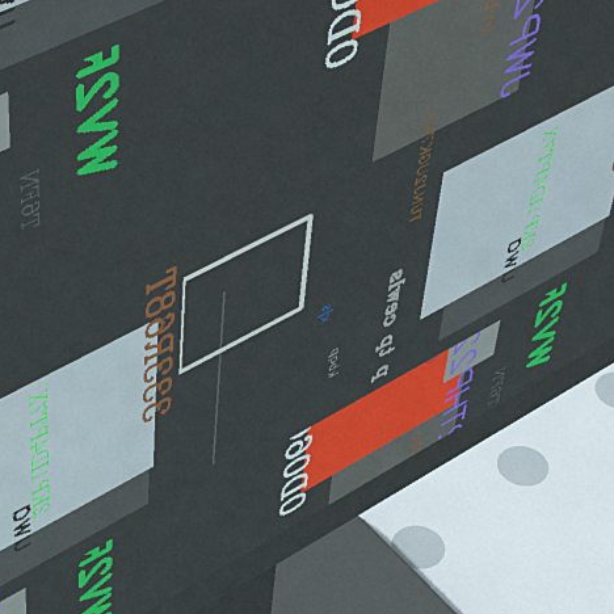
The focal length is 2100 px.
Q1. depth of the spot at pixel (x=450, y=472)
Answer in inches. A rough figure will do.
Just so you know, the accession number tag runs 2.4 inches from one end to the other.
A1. around 24 inches

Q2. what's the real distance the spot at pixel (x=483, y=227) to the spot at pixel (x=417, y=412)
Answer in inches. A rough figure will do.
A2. around 2 inches

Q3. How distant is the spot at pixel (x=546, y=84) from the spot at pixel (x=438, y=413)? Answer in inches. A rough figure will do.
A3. around 3 inches

